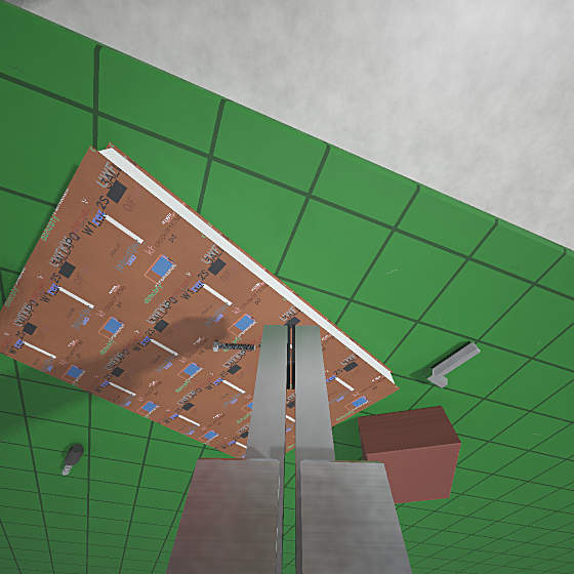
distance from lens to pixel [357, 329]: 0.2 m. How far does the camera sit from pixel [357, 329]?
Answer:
0.2 m, as you mentioned.
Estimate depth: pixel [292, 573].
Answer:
Depth: 0.508 m.
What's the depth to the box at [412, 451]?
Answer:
Depth: 0.225 m.
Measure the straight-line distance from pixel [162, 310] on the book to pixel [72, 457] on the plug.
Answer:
I get 0.215 m.
